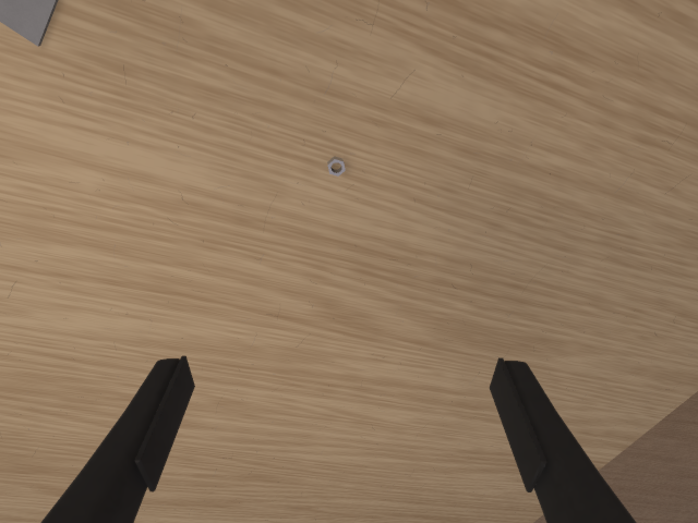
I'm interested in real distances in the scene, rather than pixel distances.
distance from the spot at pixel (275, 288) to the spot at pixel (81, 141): 6 in
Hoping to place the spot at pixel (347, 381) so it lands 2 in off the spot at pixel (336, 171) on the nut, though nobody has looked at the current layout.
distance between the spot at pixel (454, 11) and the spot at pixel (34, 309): 13 in
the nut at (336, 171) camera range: 10 in
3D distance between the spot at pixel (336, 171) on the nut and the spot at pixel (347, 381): 8 in
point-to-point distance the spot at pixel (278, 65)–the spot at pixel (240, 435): 13 in
